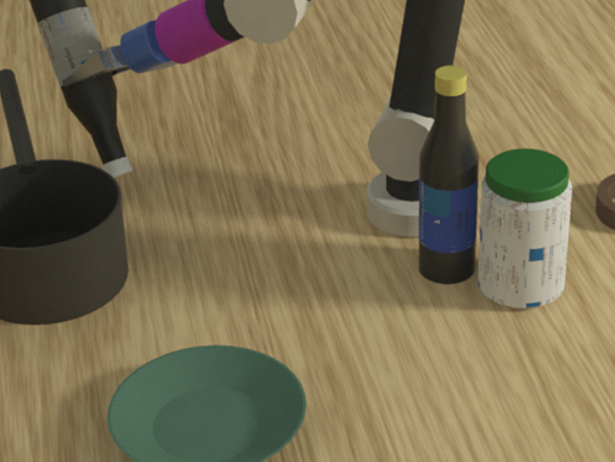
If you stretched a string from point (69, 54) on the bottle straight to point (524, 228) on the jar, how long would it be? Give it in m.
That's roughly 0.56 m.
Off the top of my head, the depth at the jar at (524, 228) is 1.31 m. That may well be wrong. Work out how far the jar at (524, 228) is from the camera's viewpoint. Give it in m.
Approximately 1.4 m.
